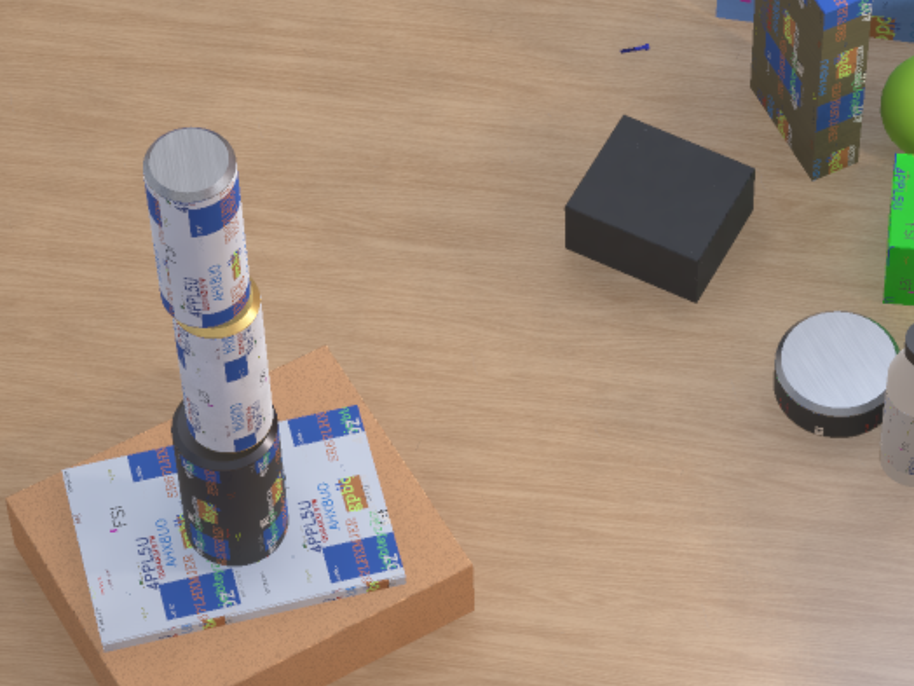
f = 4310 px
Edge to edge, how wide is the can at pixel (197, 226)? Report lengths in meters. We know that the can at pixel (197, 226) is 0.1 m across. 0.1 m
